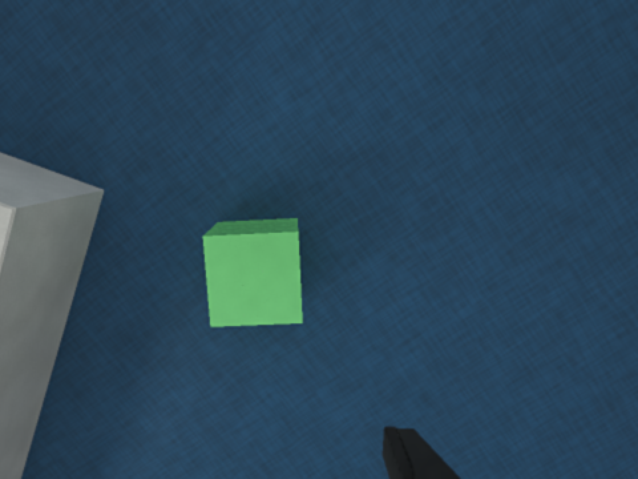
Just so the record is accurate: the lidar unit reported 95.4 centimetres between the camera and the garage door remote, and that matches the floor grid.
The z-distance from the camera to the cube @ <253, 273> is 18.9 centimetres.
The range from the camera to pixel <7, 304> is 16.1 centimetres.
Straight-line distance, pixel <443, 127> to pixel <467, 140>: 1.3 centimetres.
